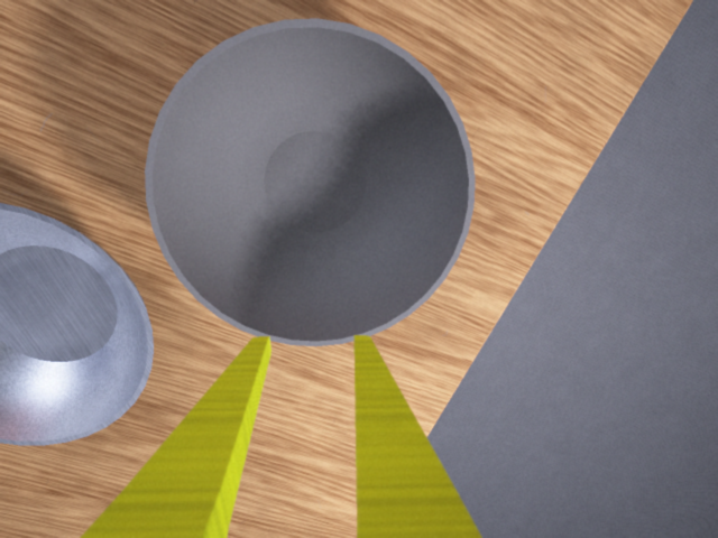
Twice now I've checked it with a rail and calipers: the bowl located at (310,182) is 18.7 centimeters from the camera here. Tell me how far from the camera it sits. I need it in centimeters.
18.7 cm
